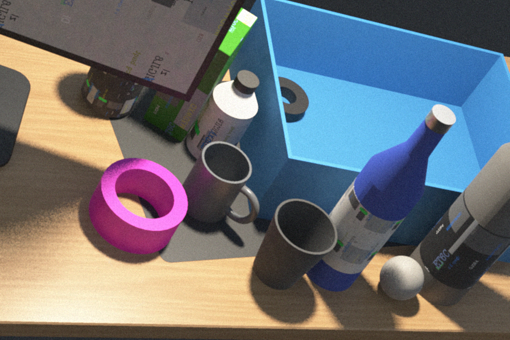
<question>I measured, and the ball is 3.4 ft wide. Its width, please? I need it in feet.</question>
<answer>About 0.2 ft, going by the photo. Is 3.4 ft a typo?</answer>
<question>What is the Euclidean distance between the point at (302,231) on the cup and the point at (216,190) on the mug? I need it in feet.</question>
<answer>0.4 ft</answer>
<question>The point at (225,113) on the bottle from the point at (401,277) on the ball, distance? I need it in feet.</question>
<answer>1 ft</answer>
